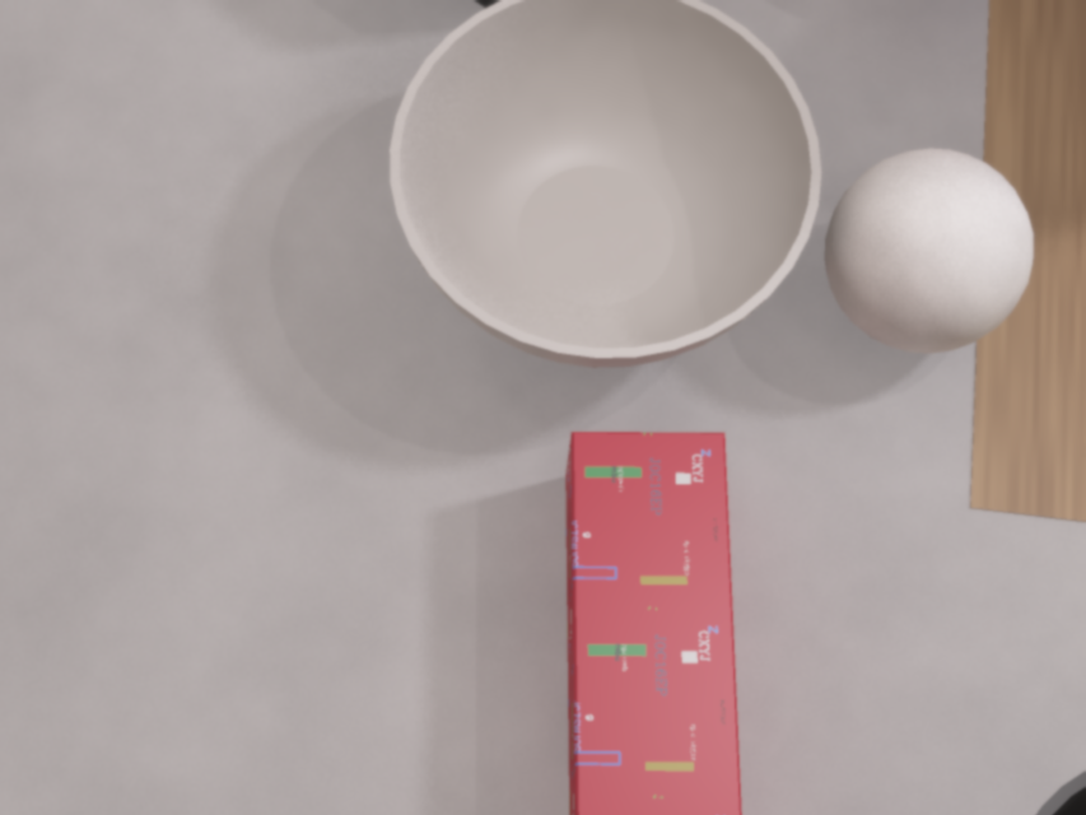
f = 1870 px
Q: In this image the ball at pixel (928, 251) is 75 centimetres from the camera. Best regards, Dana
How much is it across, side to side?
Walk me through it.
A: Depth ~ 75.0 cm, as given
Edges: (825, 251), (1033, 251)
Size in the image = 1033 - 825 = 208 px
Physical size = depth * size in the image / focal length = 75.0 * 208 / 1870 = 8.3 cm
